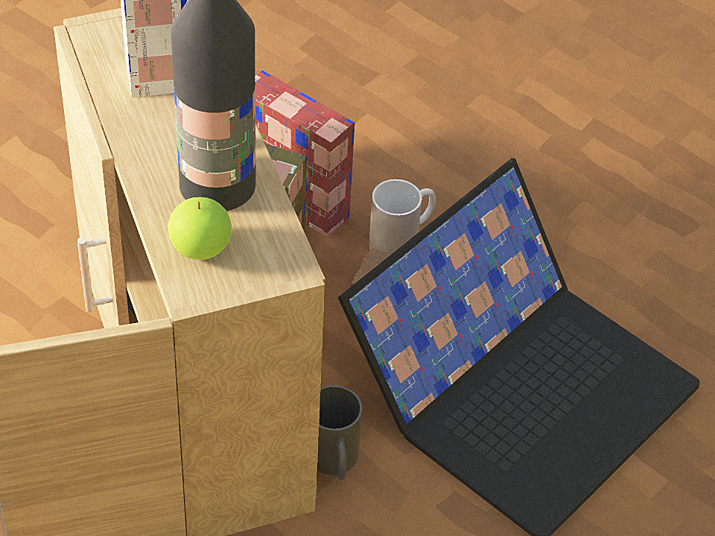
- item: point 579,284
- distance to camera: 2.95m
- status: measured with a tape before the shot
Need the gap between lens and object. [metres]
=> 2.95m.
